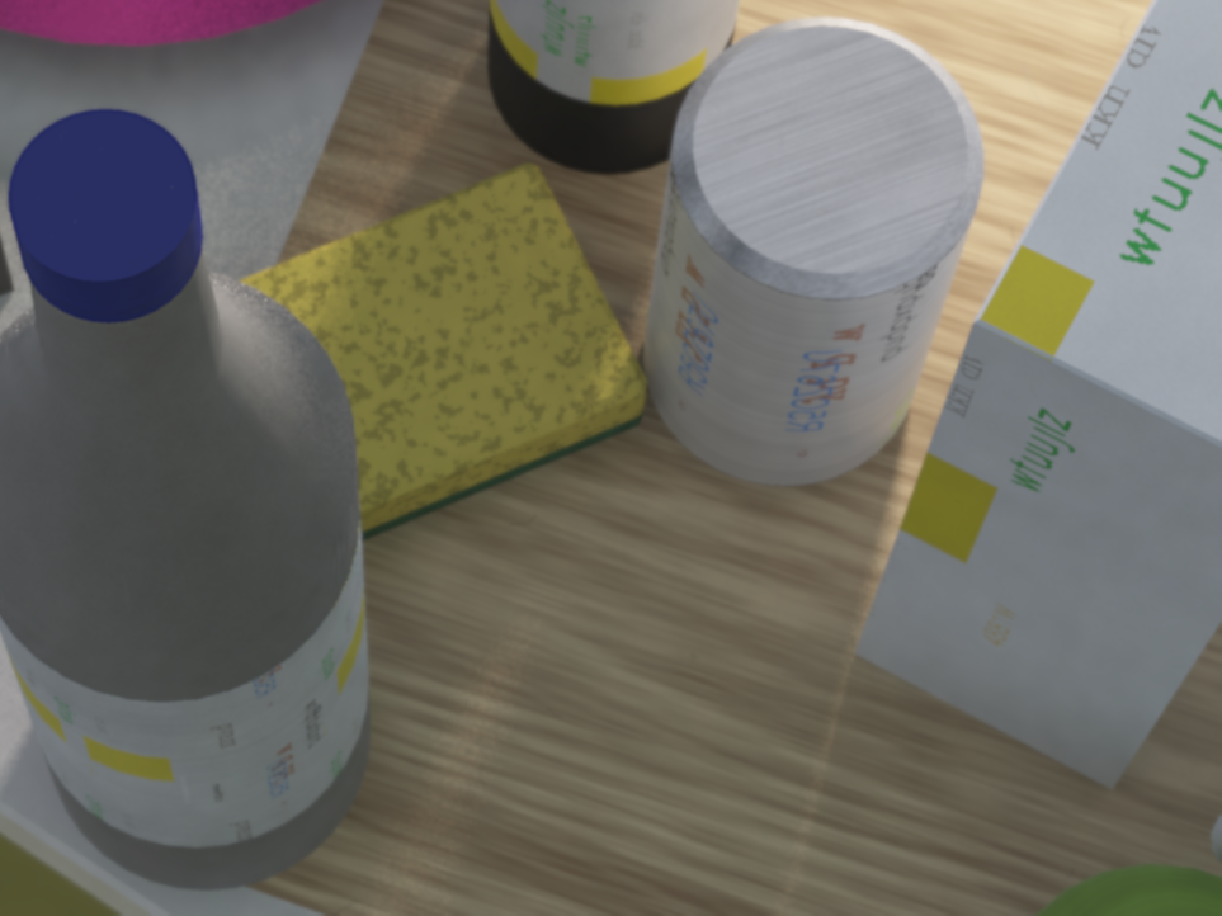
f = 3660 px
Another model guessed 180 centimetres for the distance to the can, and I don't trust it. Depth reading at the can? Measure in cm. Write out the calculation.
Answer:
True size ≈ 6.3 cm
Edge pixels: (661, 221), (950, 283)
Apparent size = sqrt((950 - 661)^2 + (283 - 221)^2) = 296 px
Depth = focal length * true size / apparent size = 3660 * 6.3 / 296 = 77.9 cm
